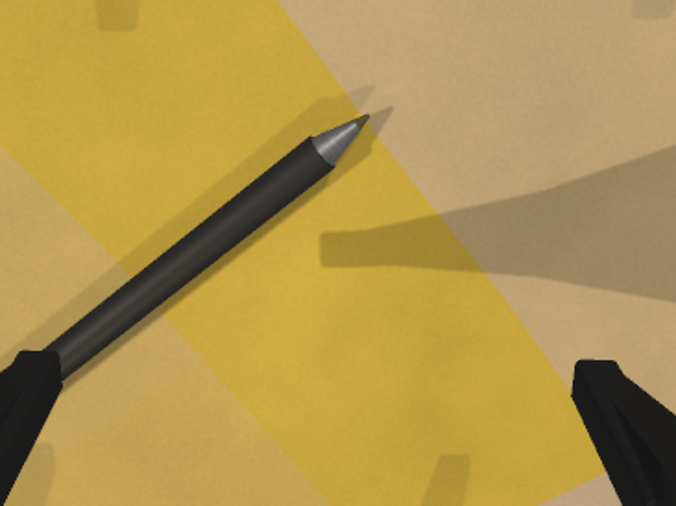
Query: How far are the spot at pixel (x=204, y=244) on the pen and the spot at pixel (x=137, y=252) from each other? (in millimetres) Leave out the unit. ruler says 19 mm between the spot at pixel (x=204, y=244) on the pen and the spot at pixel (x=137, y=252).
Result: 19
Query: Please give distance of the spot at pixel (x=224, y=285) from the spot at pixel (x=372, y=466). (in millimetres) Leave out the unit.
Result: 62
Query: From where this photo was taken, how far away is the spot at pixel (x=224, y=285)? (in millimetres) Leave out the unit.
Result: 213
